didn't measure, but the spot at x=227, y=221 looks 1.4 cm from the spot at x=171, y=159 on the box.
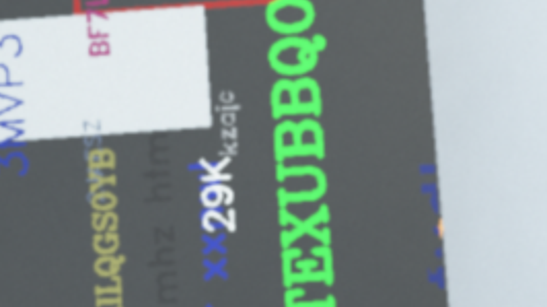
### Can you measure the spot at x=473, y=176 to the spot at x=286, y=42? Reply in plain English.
The Euclidean distance from the spot at x=473, y=176 to the spot at x=286, y=42 measures 9.6 cm.

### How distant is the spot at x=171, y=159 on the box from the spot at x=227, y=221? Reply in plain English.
A string stretched from the spot at x=171, y=159 on the box to the spot at x=227, y=221 would measure 1.7 cm.

